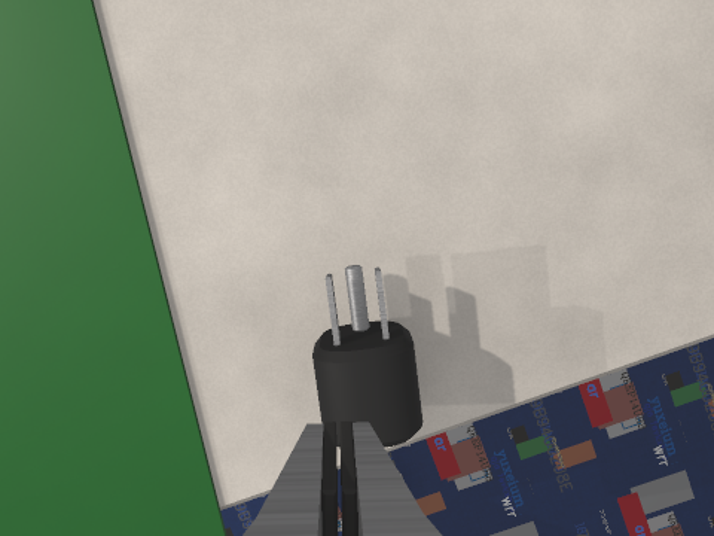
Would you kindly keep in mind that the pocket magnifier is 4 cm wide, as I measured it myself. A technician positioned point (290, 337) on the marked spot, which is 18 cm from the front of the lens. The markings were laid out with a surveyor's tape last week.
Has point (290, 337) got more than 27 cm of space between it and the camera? nope
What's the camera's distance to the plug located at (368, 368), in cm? 15 cm
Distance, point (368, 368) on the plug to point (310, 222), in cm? 5 cm
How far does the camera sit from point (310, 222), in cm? 18 cm
